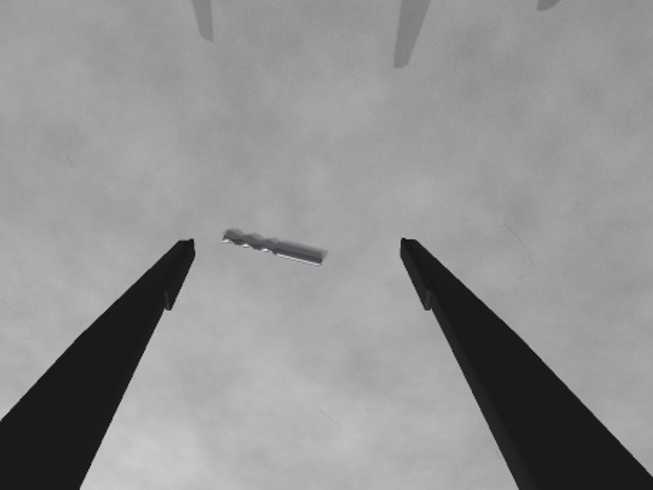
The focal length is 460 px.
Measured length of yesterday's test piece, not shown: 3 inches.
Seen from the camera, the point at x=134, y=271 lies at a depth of 10 inches.
